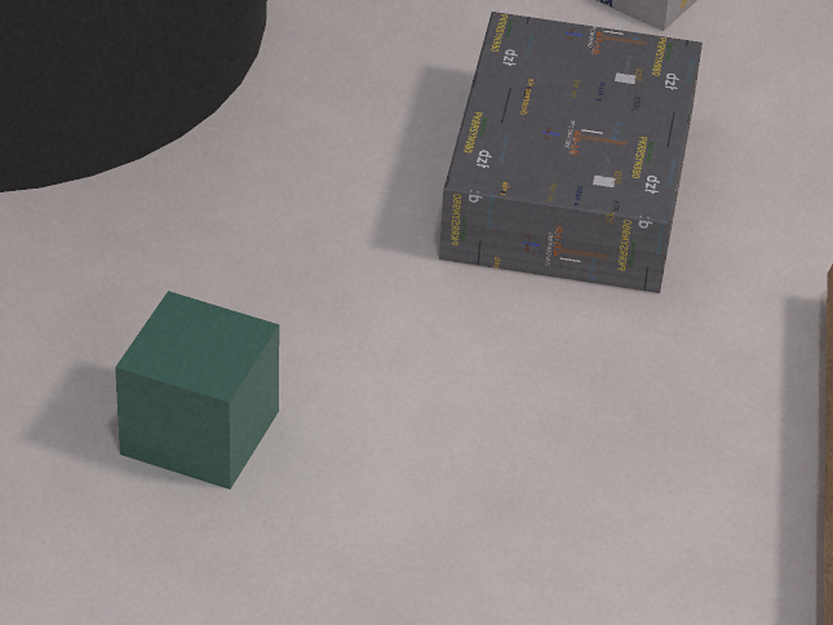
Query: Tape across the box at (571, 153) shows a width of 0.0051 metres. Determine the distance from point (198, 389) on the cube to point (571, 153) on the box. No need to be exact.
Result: approx. 0.16 metres
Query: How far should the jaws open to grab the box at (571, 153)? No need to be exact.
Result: It looks closer to 0.07 metres, so I'd double-check that 0.0051 metres.
